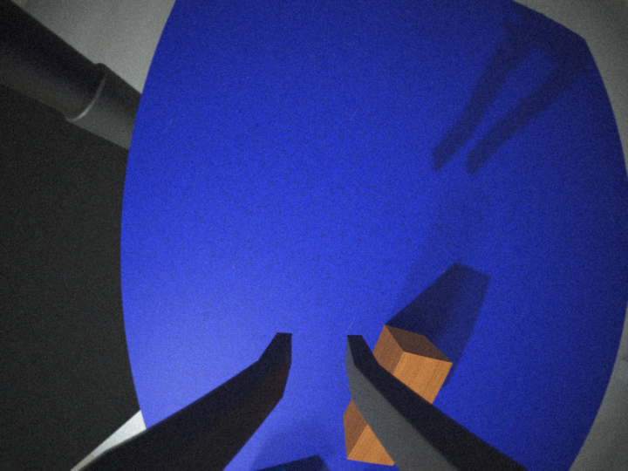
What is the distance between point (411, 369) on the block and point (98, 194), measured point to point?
Around 723 mm.
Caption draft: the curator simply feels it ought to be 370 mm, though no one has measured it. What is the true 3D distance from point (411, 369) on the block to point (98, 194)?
Around 723 mm.
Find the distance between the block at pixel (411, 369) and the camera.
Around 159 mm.
